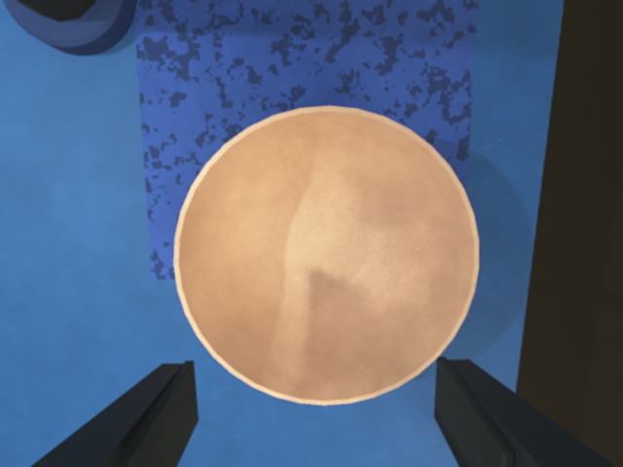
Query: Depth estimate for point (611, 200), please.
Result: Around 58 cm.
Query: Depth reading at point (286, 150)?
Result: Around 23.5 cm.
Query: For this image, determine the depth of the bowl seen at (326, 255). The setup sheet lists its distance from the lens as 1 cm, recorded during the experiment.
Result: It looks closer to 27.9 cm, so I'd double-check that 1 cm.
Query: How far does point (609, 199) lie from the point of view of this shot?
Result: Around 58.4 cm.
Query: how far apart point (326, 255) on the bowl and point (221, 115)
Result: Around 14.1 cm.
